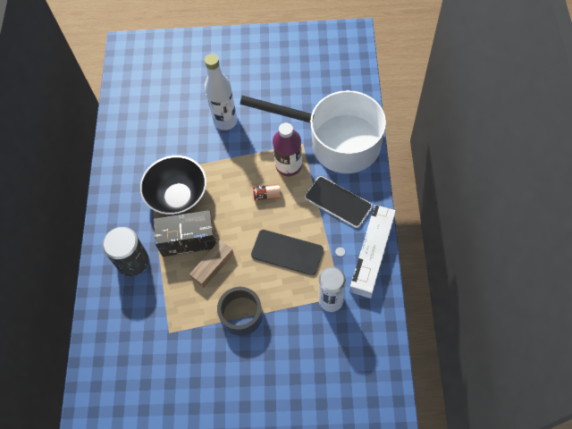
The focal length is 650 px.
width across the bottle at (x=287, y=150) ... 6 cm.
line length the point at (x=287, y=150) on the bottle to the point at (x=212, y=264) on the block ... 30 cm.
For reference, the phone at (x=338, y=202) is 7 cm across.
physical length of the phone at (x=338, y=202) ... 15 cm.
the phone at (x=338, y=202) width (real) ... 7 cm.
